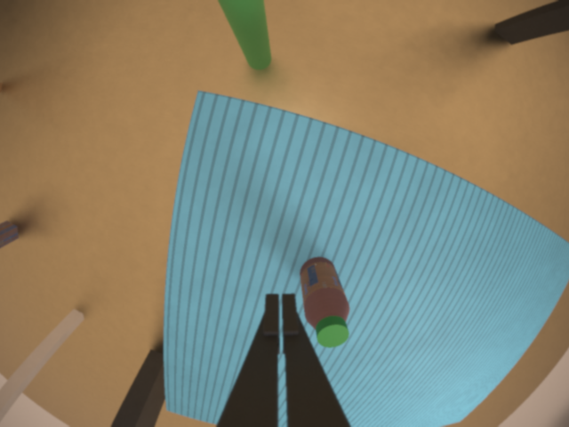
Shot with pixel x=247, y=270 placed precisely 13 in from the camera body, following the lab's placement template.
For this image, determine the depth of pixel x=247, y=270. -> The distance from the camera to pixel x=247, y=270 is 13 in.
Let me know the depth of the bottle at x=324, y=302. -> Seen from the camera, the bottle at x=324, y=302 lies at a depth of 9.4 in.
